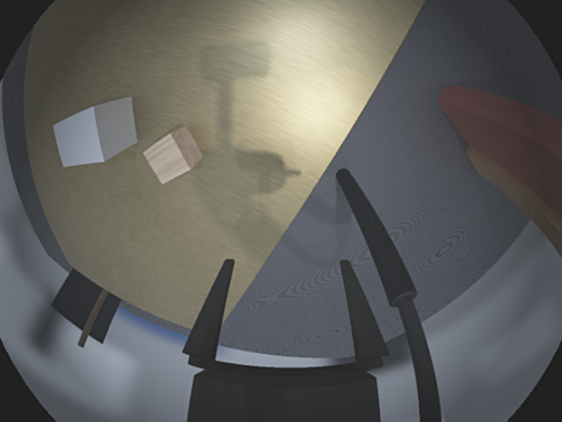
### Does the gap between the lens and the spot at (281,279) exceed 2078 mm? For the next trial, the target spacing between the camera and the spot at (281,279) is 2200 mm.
no

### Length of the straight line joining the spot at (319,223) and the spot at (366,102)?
1119 mm

